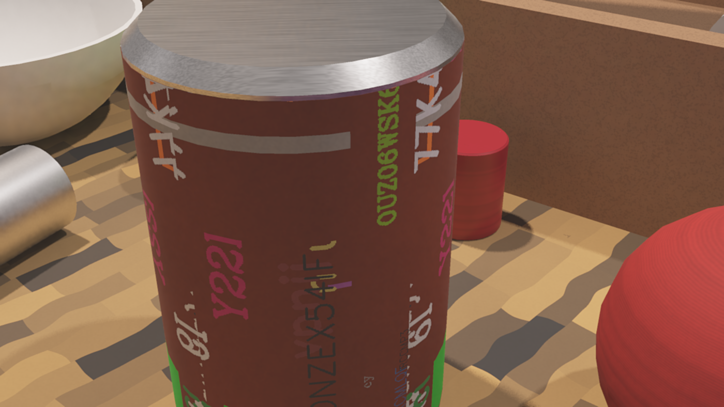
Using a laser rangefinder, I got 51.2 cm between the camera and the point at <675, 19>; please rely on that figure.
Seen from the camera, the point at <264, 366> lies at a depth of 18.5 cm.
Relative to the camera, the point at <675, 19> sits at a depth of 51.2 cm.
